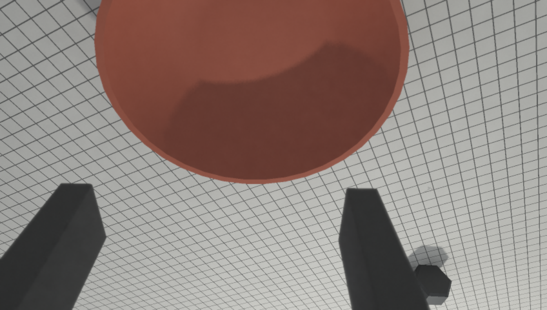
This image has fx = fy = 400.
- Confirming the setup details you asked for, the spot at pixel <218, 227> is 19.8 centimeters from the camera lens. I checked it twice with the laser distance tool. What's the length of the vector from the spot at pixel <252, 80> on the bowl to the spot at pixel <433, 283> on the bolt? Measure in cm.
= 15.3
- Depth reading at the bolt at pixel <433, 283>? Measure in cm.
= 21.5
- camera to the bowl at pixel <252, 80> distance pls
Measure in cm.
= 13.7
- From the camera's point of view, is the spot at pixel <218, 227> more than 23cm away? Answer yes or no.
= No.
